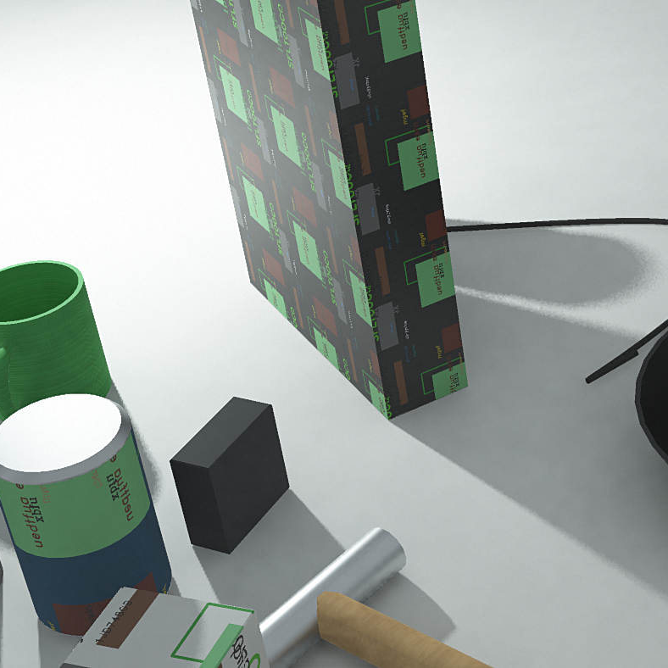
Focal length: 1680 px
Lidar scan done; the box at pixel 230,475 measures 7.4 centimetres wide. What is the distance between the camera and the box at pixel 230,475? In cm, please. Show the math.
Real size ≈ 7.4 cm, as given
Edges: (185, 523), (275, 423)
Size in pixels = √((275 − 185)² + (523 − 423)²) = 135 px
Distance = focal length × real size ÷ size in pixels = 1680 × 7.4 ÷ 135 = 92.1 cm
